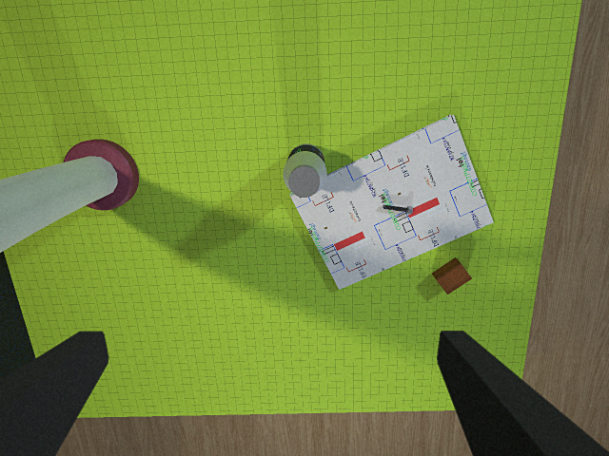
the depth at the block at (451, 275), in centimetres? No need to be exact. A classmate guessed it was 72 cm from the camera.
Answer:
52
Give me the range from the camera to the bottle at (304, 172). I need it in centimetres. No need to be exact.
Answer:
37
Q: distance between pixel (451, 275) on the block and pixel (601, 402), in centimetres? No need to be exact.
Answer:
160
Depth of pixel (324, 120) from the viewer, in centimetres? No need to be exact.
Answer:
48
